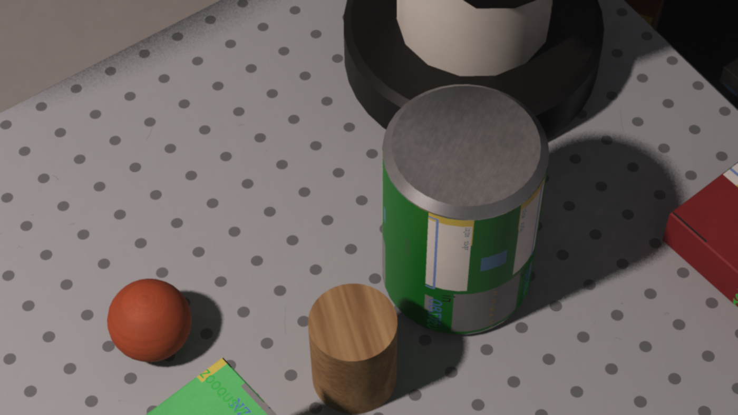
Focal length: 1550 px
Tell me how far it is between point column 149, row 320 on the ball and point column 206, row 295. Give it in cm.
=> 5.5
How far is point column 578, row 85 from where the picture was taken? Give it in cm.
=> 80.3
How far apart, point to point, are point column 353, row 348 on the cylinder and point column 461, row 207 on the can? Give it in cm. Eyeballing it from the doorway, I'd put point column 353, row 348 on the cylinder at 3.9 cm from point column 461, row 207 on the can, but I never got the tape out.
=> 8.3
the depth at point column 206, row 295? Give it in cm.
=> 77.1
